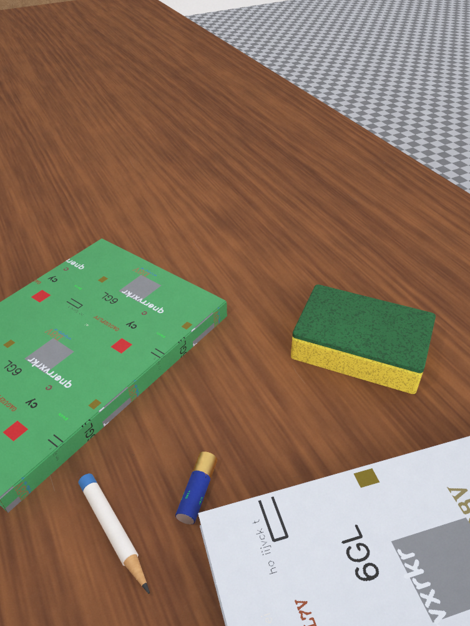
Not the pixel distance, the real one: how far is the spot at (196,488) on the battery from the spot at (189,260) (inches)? About 10.9 inches.
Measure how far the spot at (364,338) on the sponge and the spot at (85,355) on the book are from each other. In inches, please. Somewhere around 9.3 inches.
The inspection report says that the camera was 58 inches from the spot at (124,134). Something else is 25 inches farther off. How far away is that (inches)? That comes to 83 inches.
